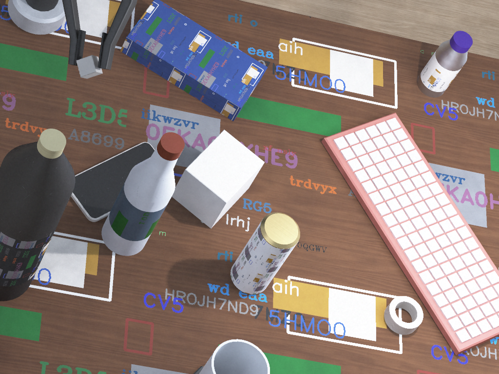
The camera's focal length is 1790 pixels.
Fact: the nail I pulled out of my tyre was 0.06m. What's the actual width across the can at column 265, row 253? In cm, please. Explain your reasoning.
Distance: about 227.7 cm
Edges: (247, 242), (282, 264)
Apparent span = sqrt((282 - 247)^2 + (264 - 242)^2) = 41 px
Actual span = distance * apparent span / focal length = 227.7 * 41 / 1790 = 5.2 cm
